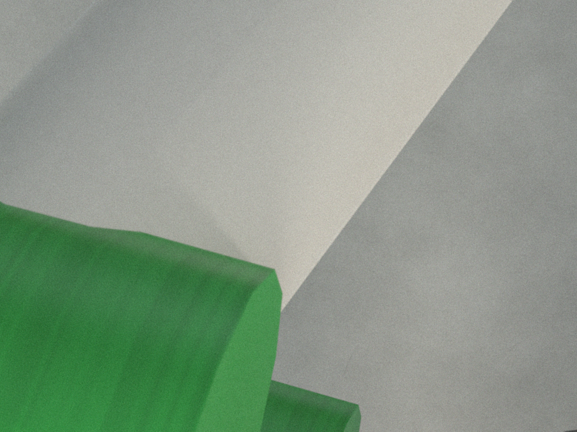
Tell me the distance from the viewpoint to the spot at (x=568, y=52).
around 105.1 centimeters
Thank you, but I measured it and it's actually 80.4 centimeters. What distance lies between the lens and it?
80.4 centimeters
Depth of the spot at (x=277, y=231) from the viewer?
around 40.1 centimeters
